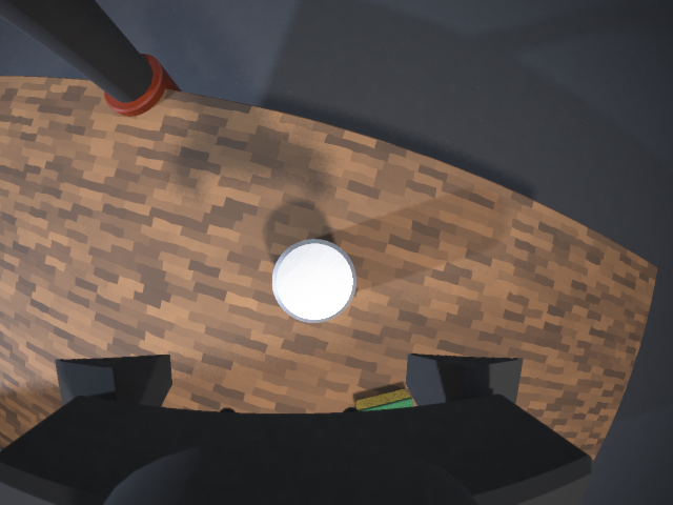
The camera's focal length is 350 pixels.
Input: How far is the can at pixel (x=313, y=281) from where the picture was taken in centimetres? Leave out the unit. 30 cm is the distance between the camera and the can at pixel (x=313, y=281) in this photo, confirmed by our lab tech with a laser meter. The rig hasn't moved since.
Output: 30
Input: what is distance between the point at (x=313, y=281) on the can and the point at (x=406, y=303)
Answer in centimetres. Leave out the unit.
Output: 16.8
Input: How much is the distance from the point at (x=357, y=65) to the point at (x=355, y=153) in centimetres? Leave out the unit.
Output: 83.9
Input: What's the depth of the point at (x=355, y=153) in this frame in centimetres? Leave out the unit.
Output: 41.5
